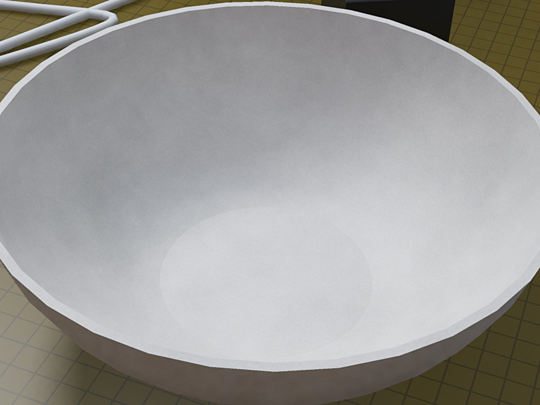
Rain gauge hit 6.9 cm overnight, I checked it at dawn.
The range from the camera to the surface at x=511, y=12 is 53.3 cm.
